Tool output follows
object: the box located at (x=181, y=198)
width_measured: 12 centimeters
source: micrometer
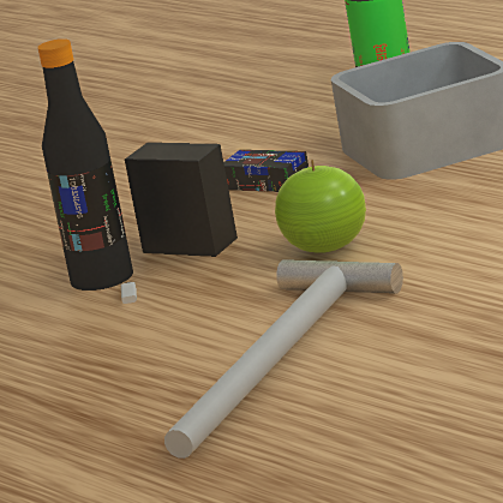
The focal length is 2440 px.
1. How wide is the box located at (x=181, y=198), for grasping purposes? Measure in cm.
12 centimeters
